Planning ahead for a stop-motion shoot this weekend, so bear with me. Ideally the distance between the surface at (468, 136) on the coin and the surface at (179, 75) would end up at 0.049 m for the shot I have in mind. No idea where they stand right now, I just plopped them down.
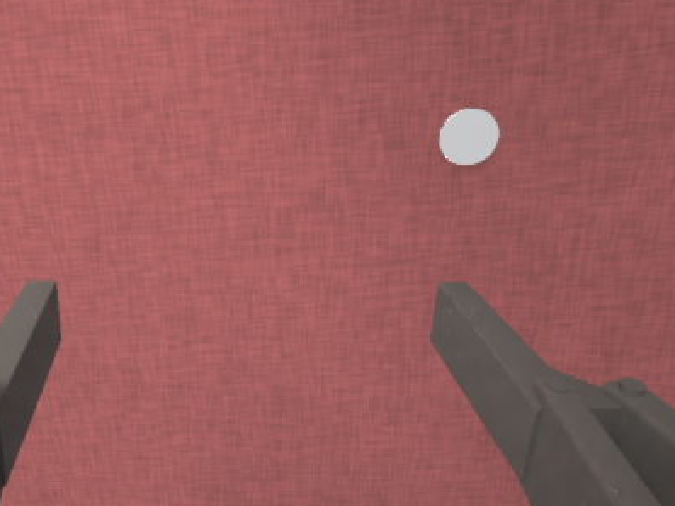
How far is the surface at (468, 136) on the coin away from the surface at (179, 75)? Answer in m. 0.116
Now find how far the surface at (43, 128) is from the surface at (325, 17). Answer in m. 0.118
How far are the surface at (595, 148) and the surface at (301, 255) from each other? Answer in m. 0.124
